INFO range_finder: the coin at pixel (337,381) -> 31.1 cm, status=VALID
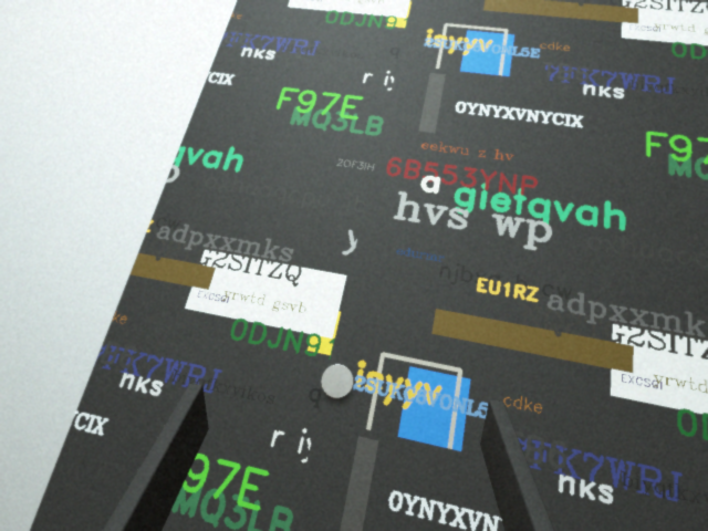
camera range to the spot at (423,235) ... 34.5 cm
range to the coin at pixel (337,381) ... 31.1 cm
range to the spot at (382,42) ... 41.2 cm
